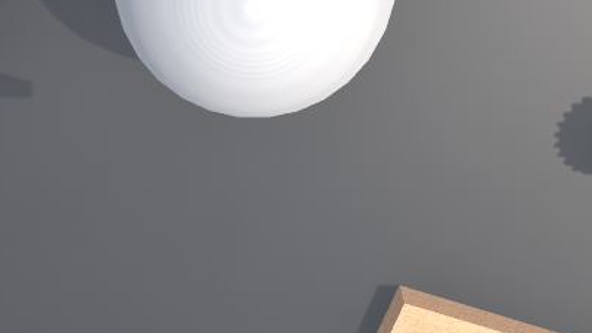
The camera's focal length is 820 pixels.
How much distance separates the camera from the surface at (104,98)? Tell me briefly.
The distance between the lens and the surface at (104,98) is 23.8 centimeters.
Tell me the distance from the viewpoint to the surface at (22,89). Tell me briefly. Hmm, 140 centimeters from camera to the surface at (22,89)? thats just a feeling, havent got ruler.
In camera coordinates, the surface at (22,89) has a depth of 23.6 centimeters.
